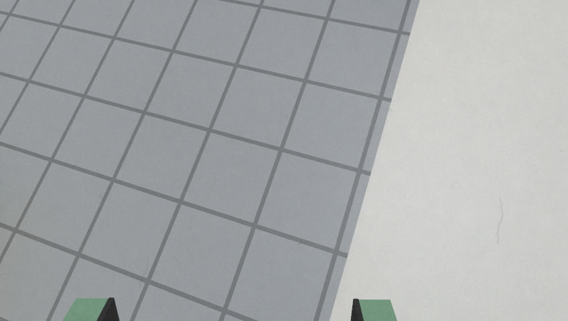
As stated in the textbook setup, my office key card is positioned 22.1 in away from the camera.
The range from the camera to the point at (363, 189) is 6.5 in.
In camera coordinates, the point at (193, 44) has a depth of 7.9 in.
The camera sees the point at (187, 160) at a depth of 7.1 in.
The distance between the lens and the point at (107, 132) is 7.5 in.
